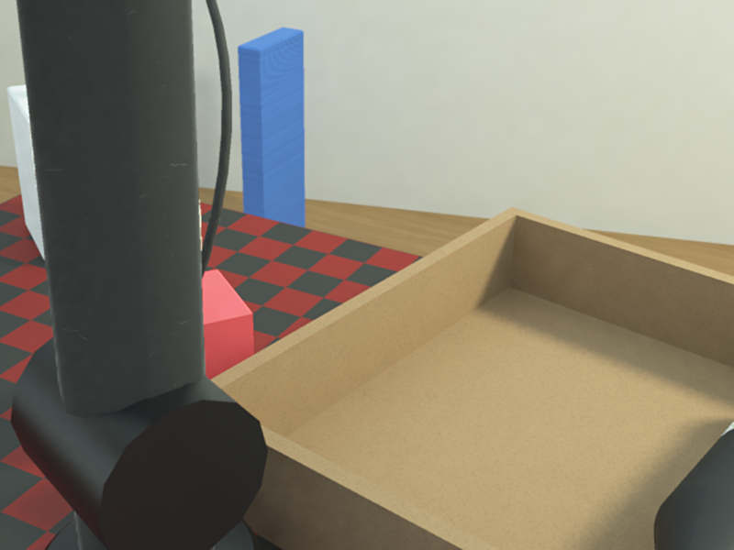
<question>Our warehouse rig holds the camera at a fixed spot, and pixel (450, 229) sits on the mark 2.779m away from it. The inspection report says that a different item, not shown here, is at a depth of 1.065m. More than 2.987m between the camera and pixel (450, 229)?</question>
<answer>no</answer>
